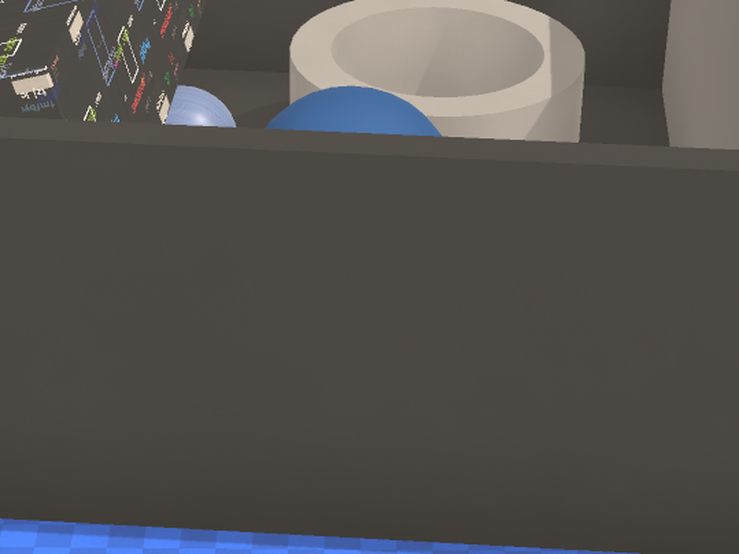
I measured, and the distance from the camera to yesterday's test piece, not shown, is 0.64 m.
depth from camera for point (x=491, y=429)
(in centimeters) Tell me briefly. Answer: Approximately 52.2 cm.
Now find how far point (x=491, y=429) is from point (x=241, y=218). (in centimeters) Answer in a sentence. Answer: I get 9 cm.
